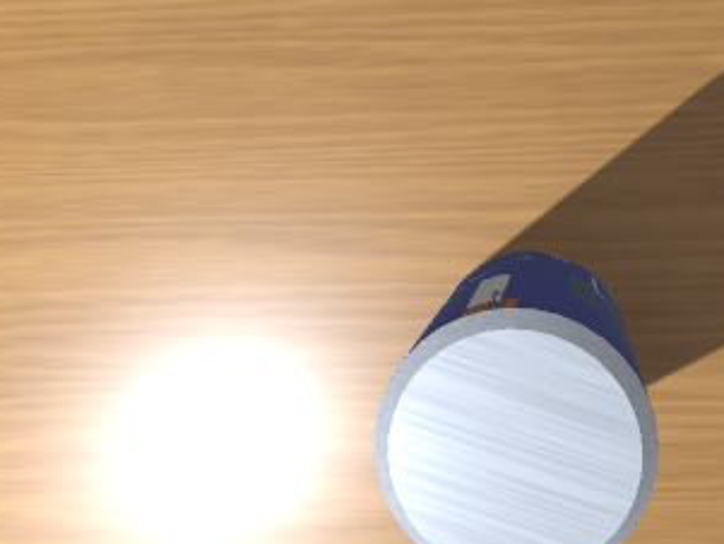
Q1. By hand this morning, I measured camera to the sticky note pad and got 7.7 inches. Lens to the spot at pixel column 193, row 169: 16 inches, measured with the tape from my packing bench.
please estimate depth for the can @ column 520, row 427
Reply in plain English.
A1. That's 9.8 inches.

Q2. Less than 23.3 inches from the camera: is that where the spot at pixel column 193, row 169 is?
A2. Yep.

